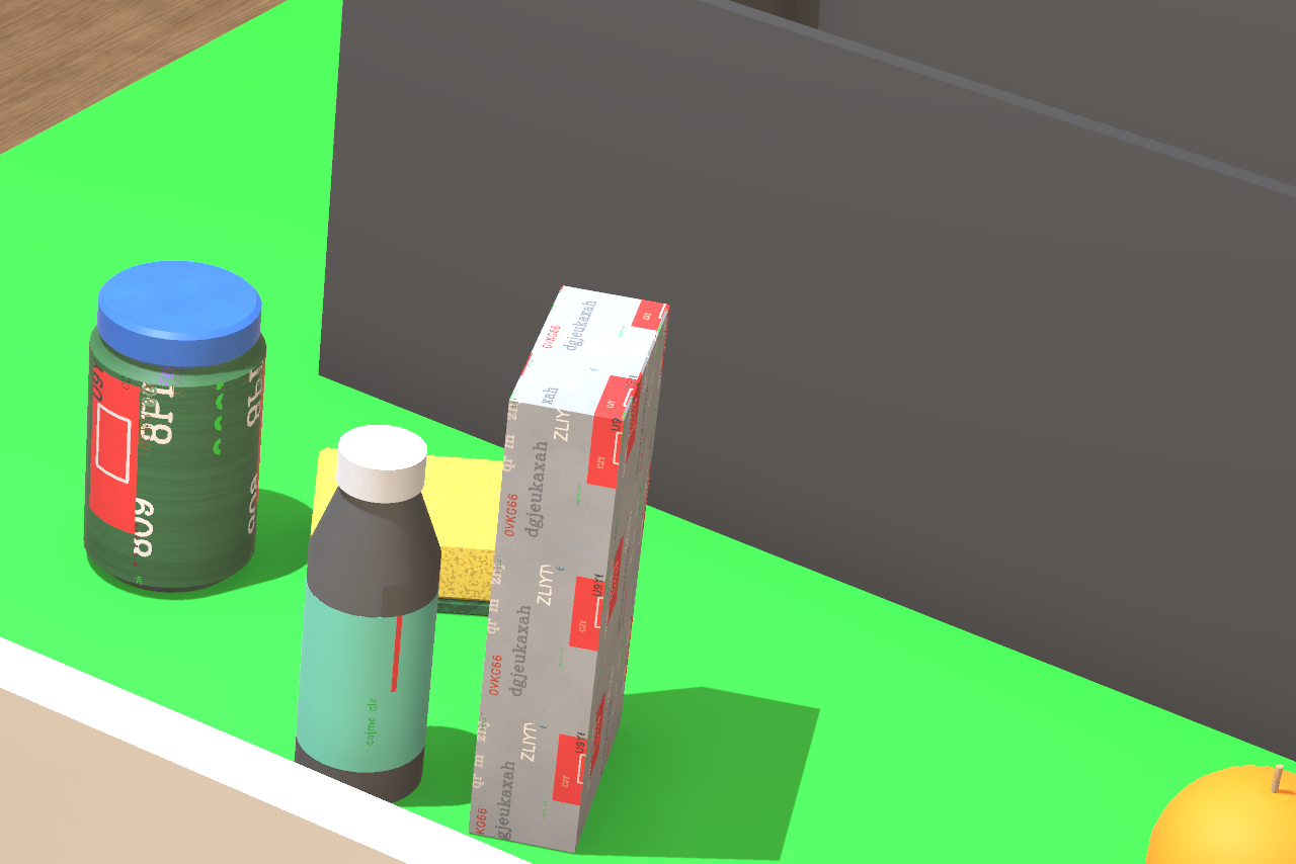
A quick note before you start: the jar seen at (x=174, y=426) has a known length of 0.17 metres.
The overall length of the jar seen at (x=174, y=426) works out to 0.17 metres.
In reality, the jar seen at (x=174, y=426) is 0.09 metres wide.
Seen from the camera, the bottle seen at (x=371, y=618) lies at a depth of 1.74 metres.
